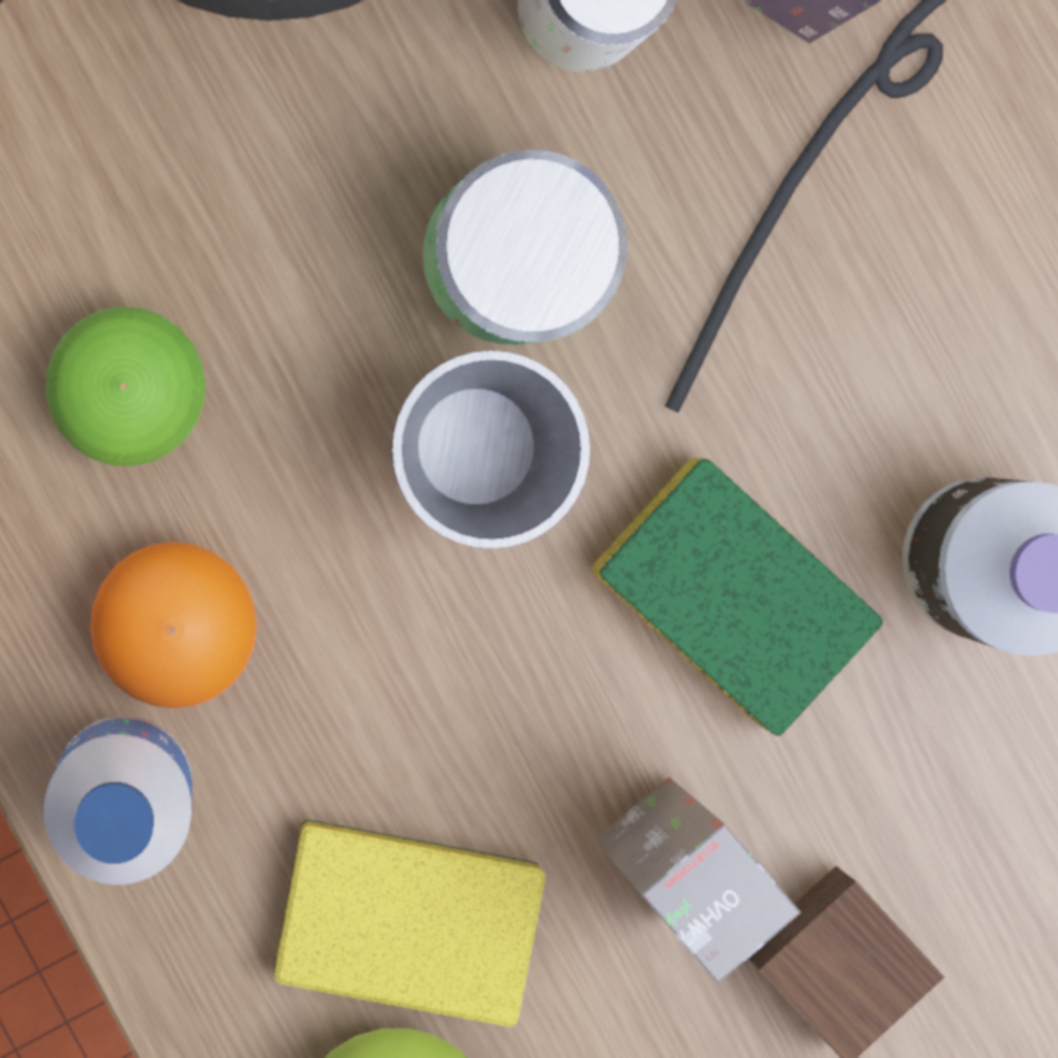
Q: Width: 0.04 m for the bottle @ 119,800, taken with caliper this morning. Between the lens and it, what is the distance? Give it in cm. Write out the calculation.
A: Actual size ≈ 4.0 cm (from the question)
Edges: (46, 800), (191, 800)
Apparent size = 191 - 46 = 145 px
Focal length ≈ 3990 px
Distance from the camera = focal length × actual size / apparent size = 3990 × 4.0 / 145 = 110.1 cm
